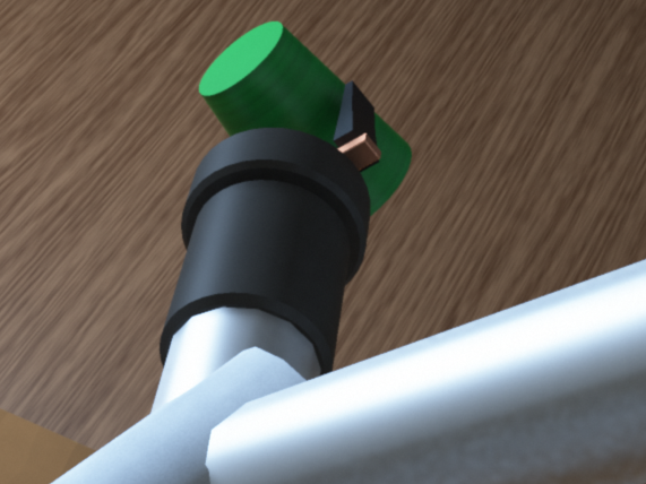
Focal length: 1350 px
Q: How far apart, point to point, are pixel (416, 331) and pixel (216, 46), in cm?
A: 83.1 cm
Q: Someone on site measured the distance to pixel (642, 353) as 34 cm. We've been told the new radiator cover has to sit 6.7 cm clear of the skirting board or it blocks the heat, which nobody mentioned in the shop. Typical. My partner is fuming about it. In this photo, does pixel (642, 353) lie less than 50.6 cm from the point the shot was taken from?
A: Yep
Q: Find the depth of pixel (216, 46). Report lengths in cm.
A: 269.7 cm
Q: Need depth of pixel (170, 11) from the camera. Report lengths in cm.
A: 277.9 cm
